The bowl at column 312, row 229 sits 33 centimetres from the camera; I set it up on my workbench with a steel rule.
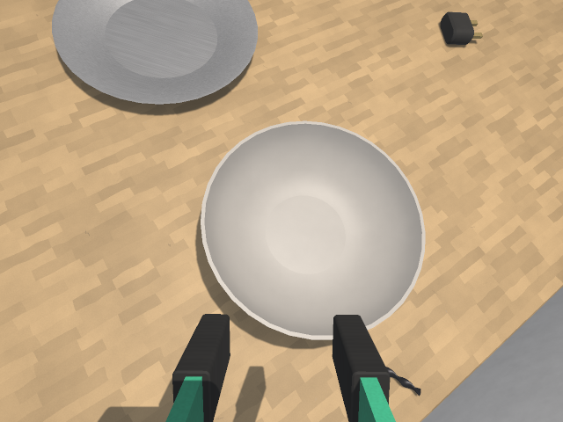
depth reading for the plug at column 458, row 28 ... 43 centimetres
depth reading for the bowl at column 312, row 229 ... 33 centimetres
